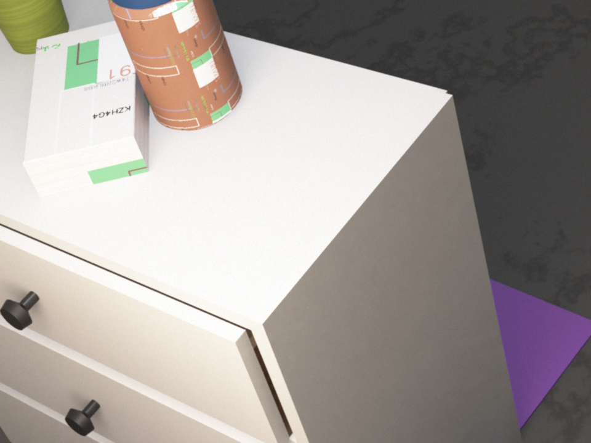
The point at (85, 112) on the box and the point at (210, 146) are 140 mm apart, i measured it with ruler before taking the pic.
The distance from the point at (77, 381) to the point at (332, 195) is 468 mm.
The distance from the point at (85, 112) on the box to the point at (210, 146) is 140 mm.
